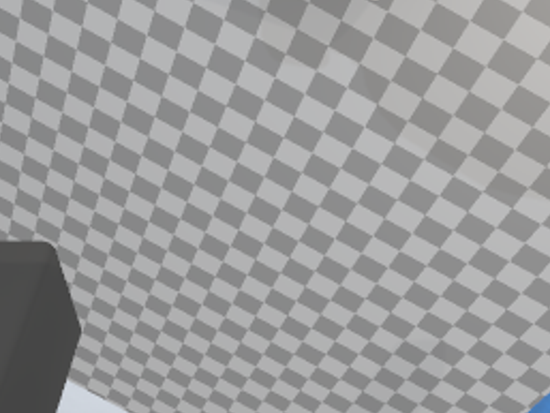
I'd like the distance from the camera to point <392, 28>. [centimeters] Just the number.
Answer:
20
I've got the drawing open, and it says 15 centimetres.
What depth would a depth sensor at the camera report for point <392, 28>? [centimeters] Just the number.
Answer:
15
